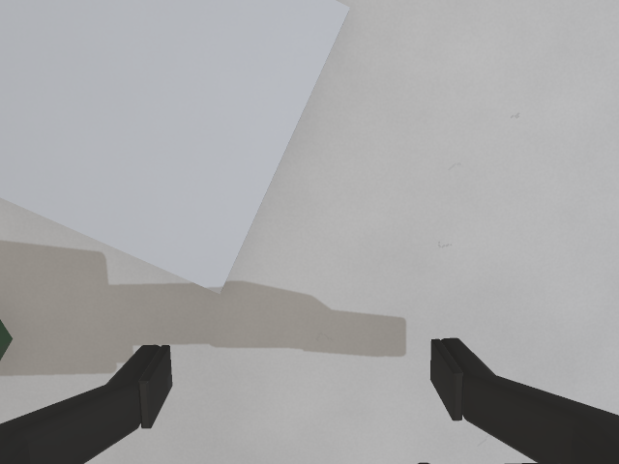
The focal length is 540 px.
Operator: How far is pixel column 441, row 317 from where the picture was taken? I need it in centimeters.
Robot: Approximately 15.9 cm.
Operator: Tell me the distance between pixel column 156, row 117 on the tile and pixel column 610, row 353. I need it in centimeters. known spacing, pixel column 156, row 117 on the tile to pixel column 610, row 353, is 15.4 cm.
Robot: 15.4 cm
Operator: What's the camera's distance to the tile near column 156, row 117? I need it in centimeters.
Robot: It's 15.1 cm away.
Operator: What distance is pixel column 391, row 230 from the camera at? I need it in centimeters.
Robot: The depth is 16.1 cm.
